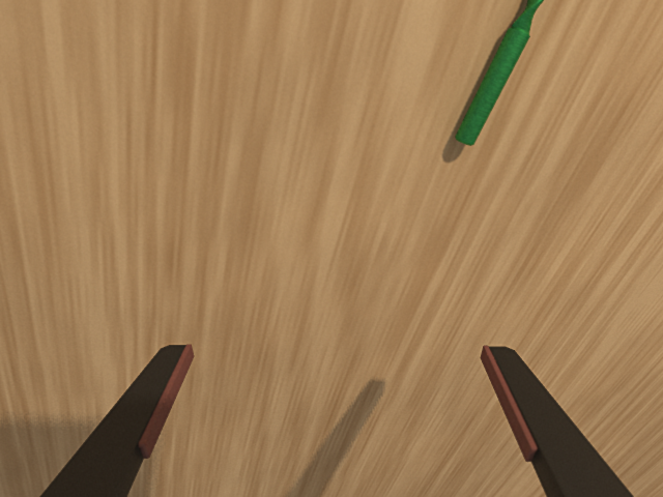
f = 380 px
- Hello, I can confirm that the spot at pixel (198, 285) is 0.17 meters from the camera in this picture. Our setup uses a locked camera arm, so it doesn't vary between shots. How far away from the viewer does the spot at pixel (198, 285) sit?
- 0.17 meters
